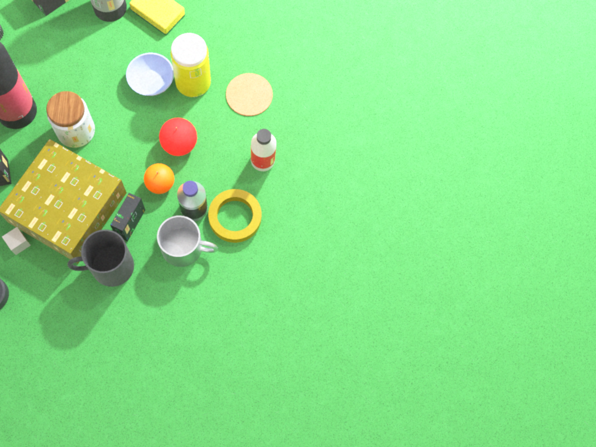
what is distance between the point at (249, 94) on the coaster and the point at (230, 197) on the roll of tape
Around 0.25 m.
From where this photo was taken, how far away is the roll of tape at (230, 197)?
Around 1.72 m.
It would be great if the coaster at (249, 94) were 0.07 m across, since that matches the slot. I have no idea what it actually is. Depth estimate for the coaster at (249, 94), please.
Around 1.82 m.
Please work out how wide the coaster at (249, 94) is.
Around 0.1 m.
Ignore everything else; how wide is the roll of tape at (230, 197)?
Around 0.11 m.
